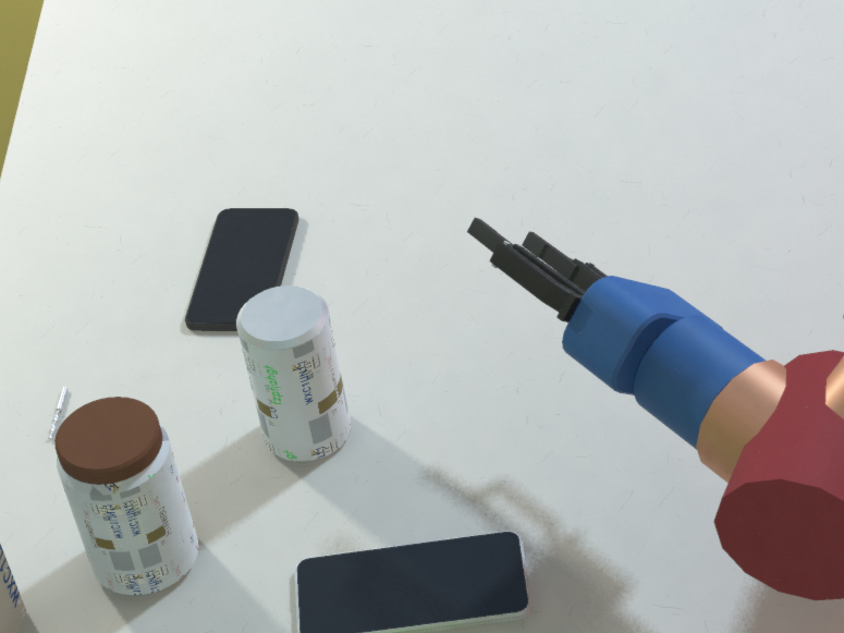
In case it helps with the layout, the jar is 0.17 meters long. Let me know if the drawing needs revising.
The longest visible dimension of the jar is 0.17 meters.
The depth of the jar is 1.69 meters.
